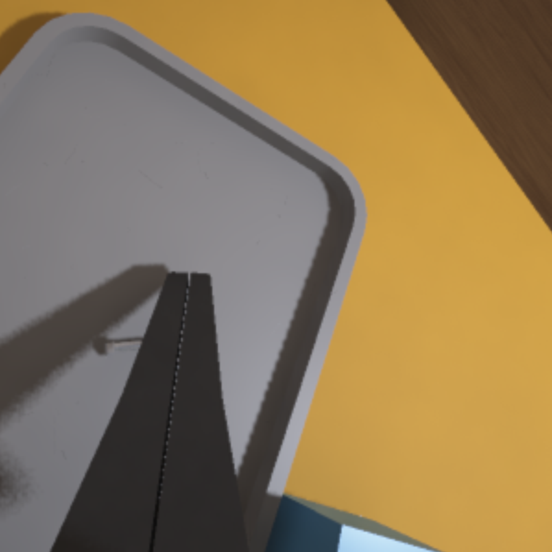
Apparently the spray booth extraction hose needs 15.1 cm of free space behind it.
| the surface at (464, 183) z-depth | 23.6 cm. |
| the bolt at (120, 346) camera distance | 14.8 cm. |
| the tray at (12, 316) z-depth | 13.9 cm. |
